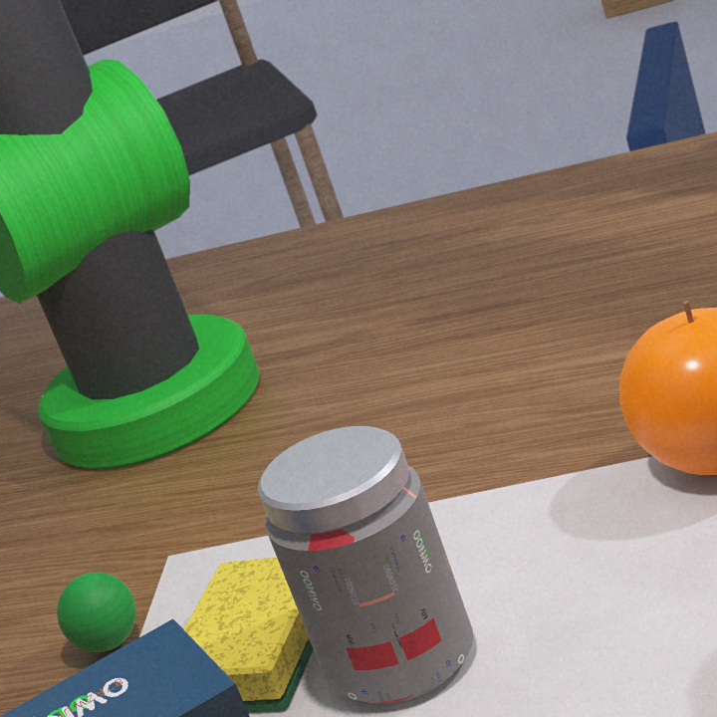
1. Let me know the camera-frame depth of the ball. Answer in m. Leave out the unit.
0.779
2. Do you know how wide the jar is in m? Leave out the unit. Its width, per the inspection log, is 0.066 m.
0.066
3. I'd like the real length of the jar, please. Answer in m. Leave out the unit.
0.116
